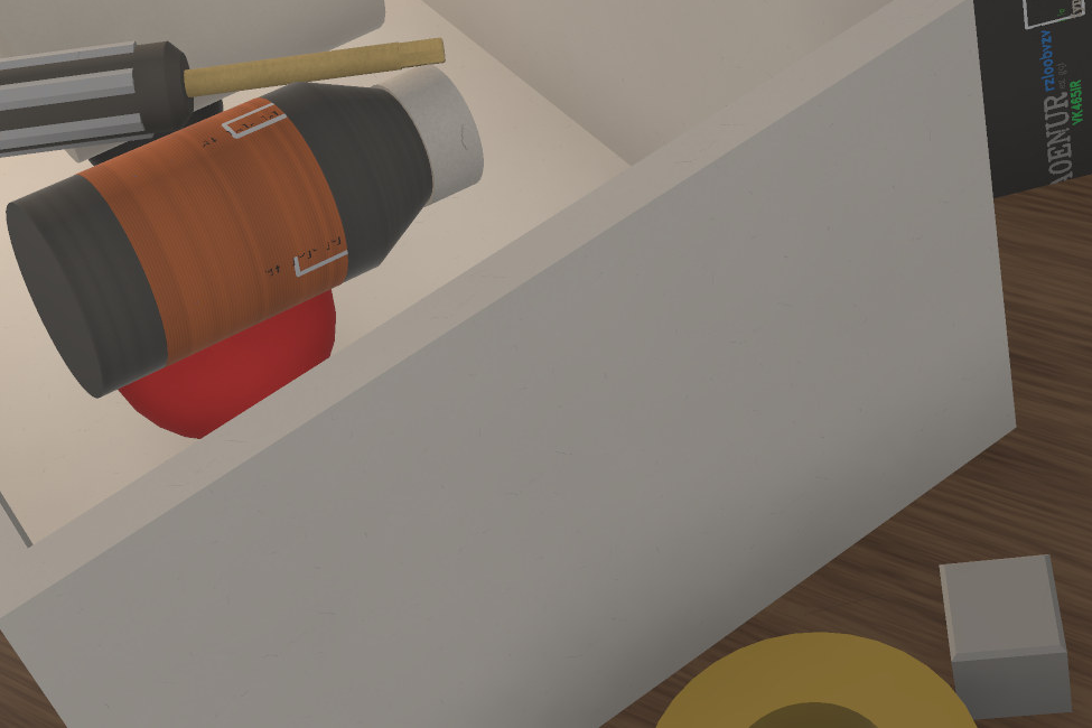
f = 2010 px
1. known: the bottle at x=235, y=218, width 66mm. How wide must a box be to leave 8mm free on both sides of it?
82mm
